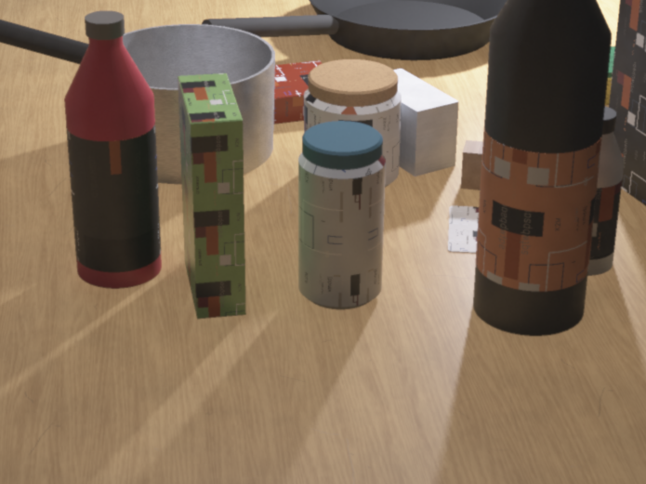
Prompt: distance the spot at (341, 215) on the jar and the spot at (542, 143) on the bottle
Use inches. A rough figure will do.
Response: approximately 7 inches

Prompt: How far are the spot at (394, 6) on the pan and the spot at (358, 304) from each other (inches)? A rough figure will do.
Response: approximately 28 inches

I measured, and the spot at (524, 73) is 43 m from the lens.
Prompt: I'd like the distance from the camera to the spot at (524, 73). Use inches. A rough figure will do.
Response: Roughly 43 inches. The 43 m figure must have the wrong number or unit.

